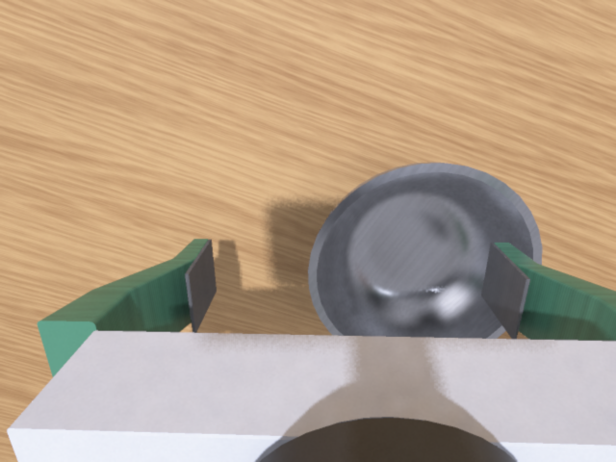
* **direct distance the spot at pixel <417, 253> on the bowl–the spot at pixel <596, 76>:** 3.5 in
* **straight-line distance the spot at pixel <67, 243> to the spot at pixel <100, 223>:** 0.7 in
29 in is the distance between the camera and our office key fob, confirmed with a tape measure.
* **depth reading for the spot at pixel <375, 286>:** 6.8 in
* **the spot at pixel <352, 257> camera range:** 6.6 in
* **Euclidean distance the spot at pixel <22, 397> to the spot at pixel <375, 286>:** 7.5 in
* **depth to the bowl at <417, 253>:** 6.6 in
